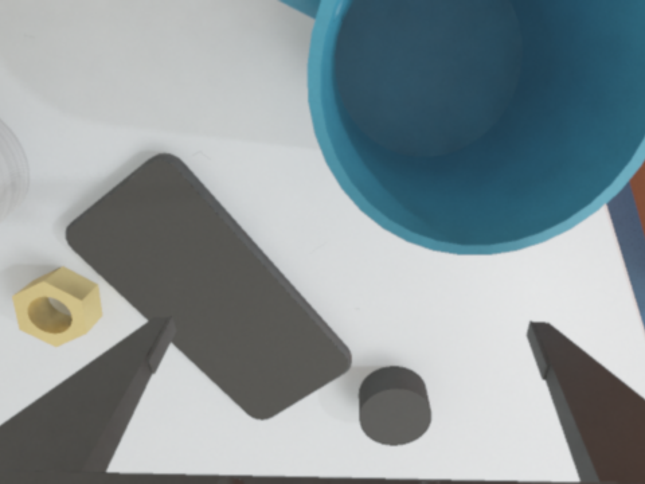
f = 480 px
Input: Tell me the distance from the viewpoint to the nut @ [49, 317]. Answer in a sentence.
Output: The z-distance from the camera to the nut @ [49, 317] is 0.256 meters.
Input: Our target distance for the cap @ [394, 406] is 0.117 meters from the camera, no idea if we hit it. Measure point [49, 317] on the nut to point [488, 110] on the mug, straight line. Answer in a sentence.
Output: Point [49, 317] on the nut and point [488, 110] on the mug are 0.235 meters apart.
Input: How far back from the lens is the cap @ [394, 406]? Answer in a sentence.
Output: The depth at the cap @ [394, 406] is 0.253 meters.
